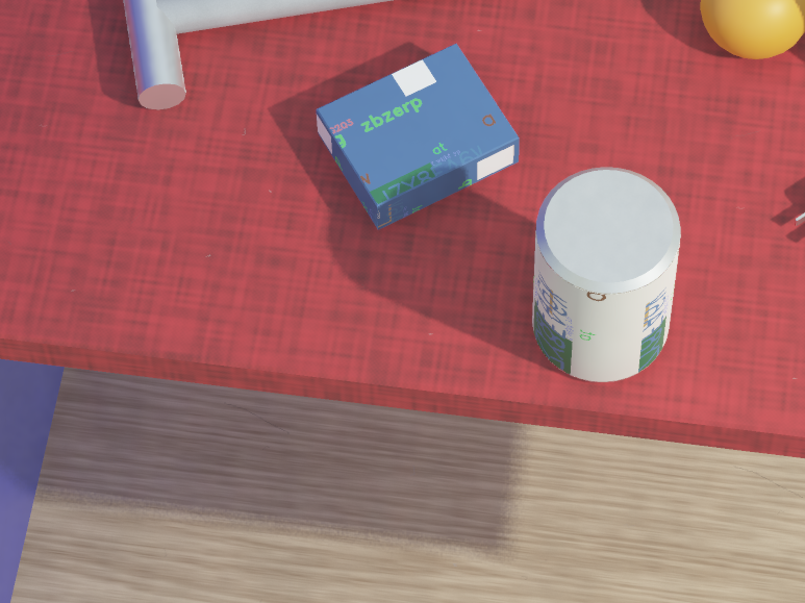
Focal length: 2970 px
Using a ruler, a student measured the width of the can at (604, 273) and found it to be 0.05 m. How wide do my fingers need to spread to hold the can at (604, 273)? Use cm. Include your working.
Real size: about 5.0 cm (your figure)
Answer: 5.0 cm
